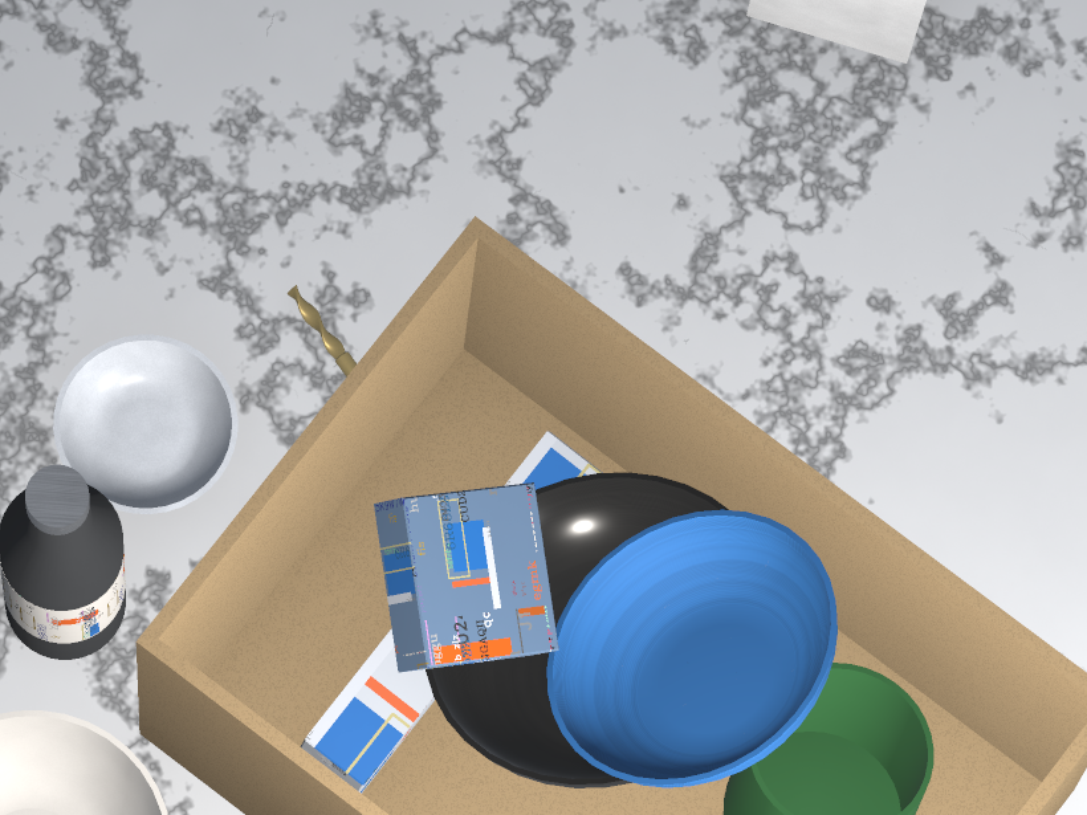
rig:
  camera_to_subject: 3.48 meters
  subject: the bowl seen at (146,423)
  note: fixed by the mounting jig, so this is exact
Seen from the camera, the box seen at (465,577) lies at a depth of 3.28 meters.
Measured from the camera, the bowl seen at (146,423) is 3.48 meters away.
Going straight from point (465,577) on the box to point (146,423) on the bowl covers 0.25 meters.
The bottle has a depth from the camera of 3.32 meters.
